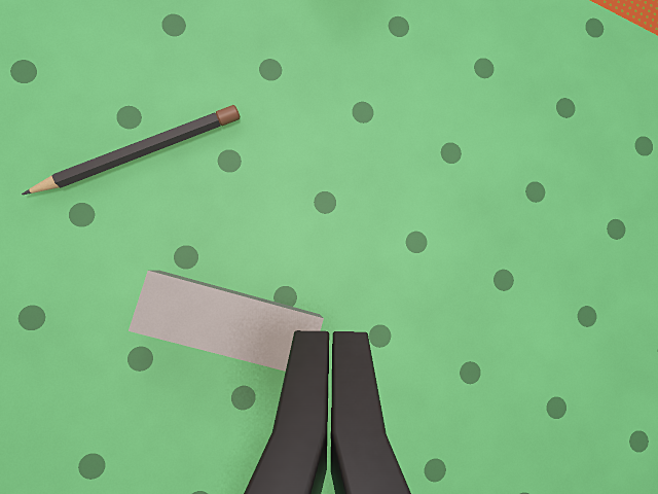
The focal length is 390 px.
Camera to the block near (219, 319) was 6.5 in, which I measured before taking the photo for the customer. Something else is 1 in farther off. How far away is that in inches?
7.5
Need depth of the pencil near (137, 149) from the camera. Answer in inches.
6.9
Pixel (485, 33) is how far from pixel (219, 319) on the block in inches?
7.7
